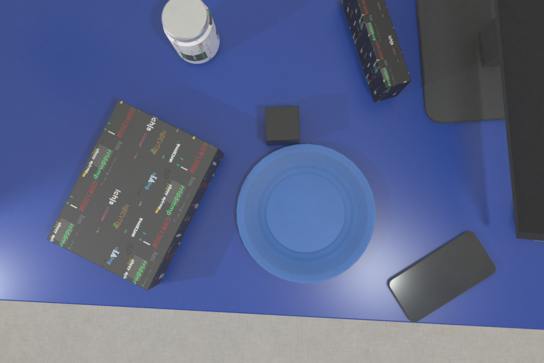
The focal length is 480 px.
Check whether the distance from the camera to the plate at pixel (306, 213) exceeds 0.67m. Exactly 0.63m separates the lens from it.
Nope.
